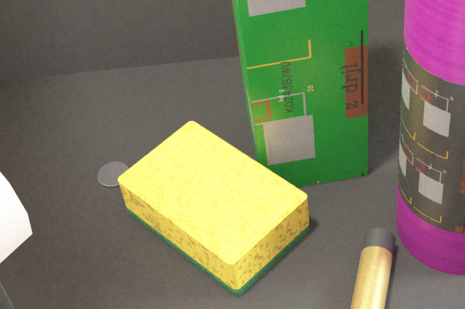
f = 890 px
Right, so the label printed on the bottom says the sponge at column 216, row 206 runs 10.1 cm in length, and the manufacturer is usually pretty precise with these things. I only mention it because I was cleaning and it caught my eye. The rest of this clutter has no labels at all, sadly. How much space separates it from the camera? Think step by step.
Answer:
Physical size = 10.1 cm (from the question)
Endpoints: (150, 152), (283, 255)
Size in pixels = sqrt((283 - 150)^2 + (255 - 152)^2) = 168 px
Distance = focal length * physical size / size in pixels = 890 * 10.1 / 168 = 53.5 cm
